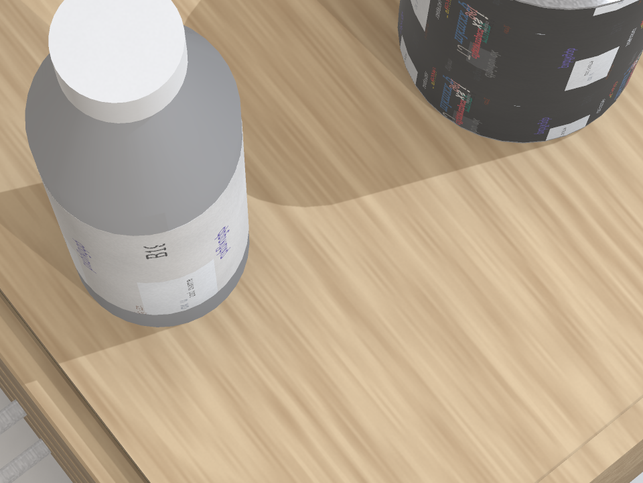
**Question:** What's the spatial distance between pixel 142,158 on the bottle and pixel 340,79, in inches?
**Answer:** approx 6.1 inches

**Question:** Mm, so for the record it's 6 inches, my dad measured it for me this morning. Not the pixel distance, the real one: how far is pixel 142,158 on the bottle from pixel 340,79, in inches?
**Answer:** You said it's 6 inches.

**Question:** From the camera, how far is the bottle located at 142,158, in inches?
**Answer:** 17.7 inches from the camera.

